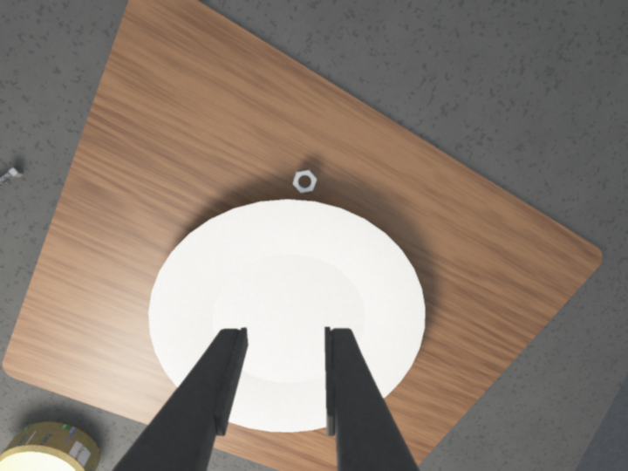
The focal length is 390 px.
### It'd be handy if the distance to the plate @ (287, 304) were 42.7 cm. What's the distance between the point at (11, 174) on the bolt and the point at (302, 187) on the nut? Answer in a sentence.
A straight line from the point at (11, 174) on the bolt to the point at (302, 187) on the nut would be 21.5 cm long.

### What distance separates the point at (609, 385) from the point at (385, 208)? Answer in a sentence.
Taking depth into account, the point at (609, 385) and the point at (385, 208) are 31.7 cm apart.

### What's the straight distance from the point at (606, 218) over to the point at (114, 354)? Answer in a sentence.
The segment joining the point at (606, 218) and the point at (114, 354) has a length of 45.2 cm.

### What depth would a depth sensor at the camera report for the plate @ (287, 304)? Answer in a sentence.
The distance between the lens and the plate @ (287, 304) is 34.3 cm.

